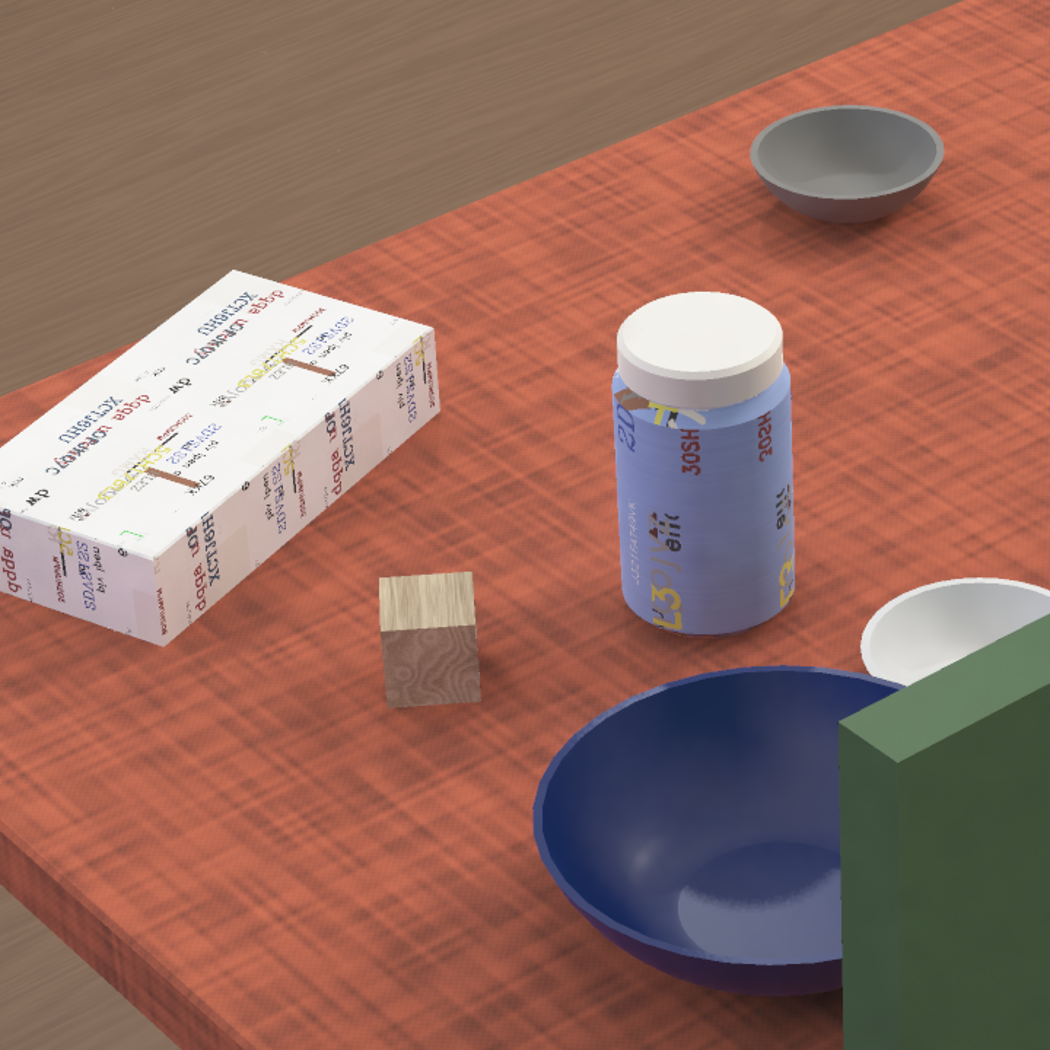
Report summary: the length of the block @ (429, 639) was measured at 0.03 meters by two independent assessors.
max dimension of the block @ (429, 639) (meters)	0.03
